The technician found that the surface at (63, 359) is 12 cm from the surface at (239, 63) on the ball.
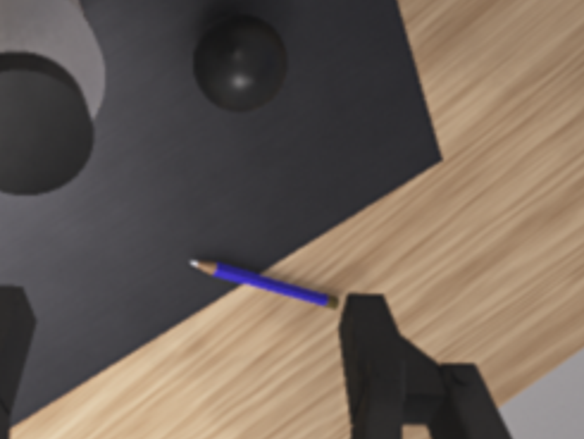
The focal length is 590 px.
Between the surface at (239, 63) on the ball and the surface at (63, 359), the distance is 12 cm.
